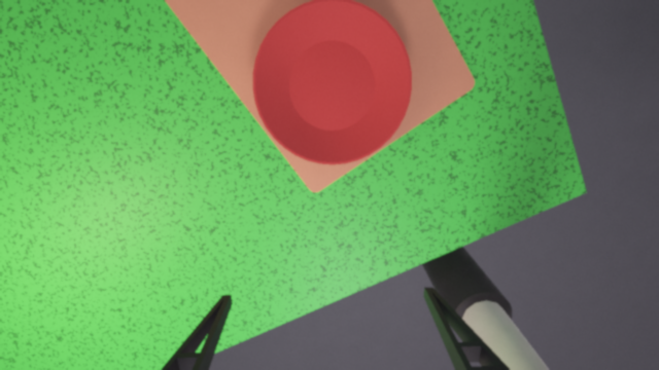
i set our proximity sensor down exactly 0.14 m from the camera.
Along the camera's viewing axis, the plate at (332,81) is 0.4 m out.
